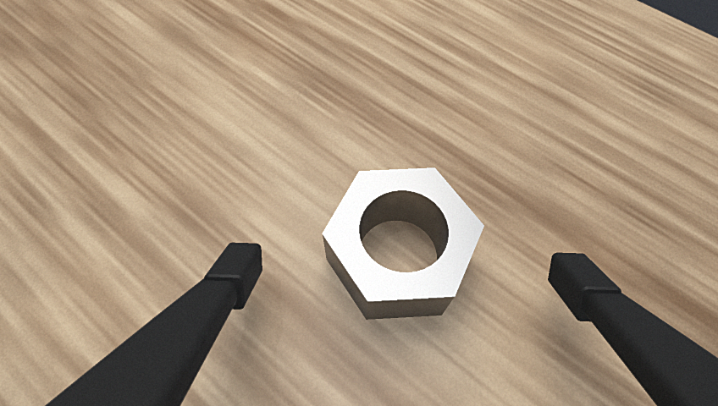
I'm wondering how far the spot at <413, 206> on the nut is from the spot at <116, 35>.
14.2 centimeters

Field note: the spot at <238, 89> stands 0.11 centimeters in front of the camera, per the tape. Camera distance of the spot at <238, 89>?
That 0.11 centimeters doesn't fit this picture. I'd estimate 17.4 centimeters.

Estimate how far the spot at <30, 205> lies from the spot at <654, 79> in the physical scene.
22.9 centimeters

